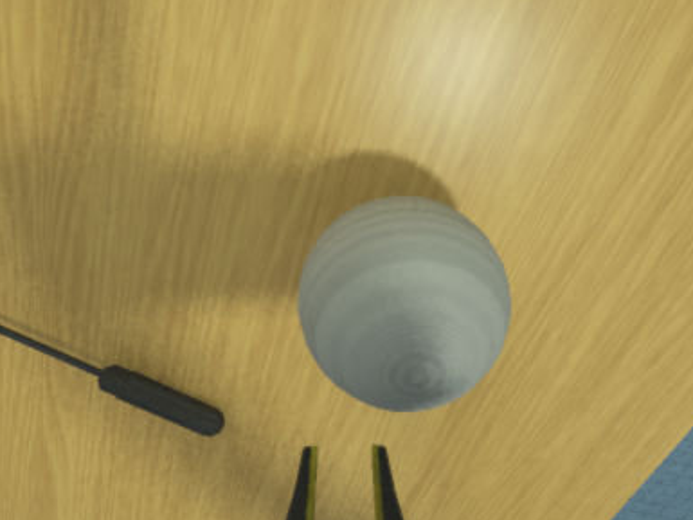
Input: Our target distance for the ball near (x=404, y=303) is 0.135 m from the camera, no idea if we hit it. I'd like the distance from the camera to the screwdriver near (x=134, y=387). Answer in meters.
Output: Approximately 0.204 m.
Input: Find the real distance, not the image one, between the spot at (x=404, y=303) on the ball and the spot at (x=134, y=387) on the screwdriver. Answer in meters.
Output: Approximately 0.137 m.
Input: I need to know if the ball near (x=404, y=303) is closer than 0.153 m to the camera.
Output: Yes.
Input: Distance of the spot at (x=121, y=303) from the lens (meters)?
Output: Approximately 0.193 m.
